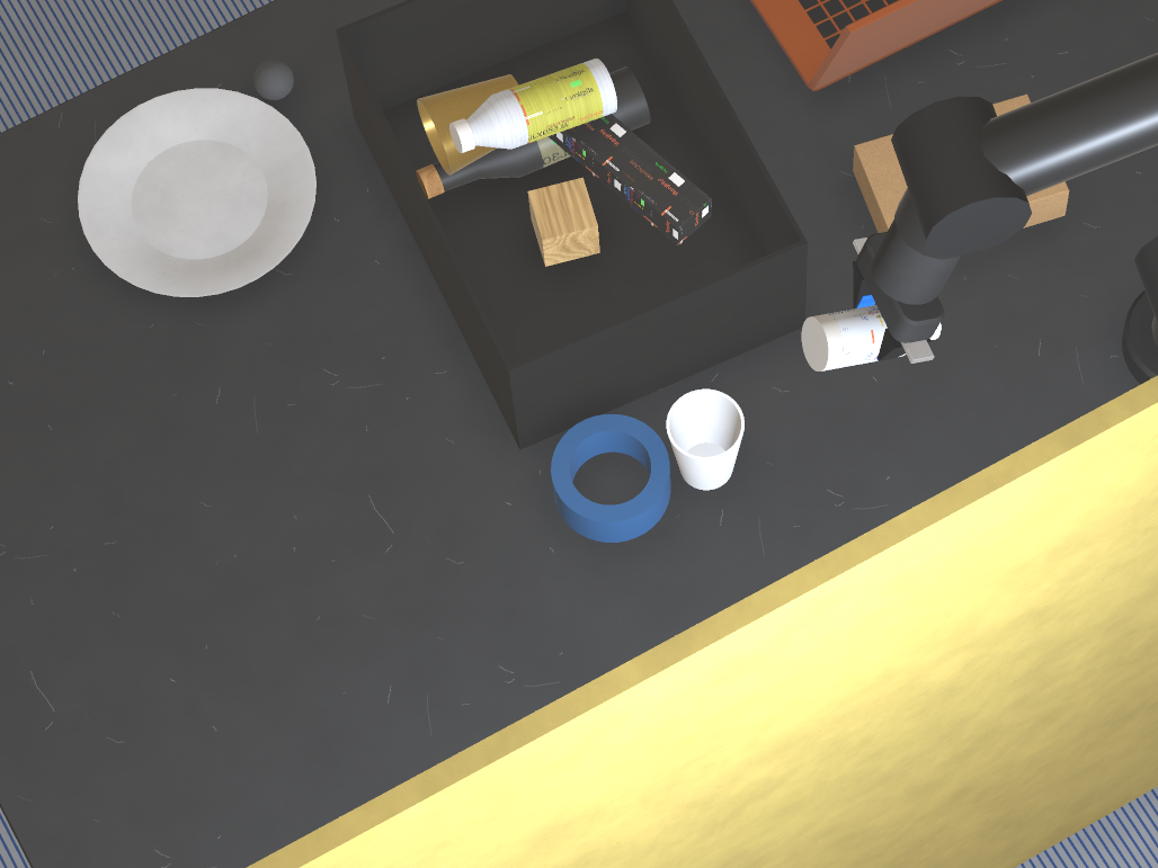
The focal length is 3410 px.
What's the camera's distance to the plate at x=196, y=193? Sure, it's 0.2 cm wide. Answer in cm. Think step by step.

0.2 cm can't be right, so I'll go by the picture.
Physical size ≈ 23.1 cm
Edges: (78, 192), (314, 192)
Size in pixels = 314 − 78 = 236 px
Distance from the camera = focal length × physical size / size in pixels = 3410 × 23.1 / 236 = 333.8 cm
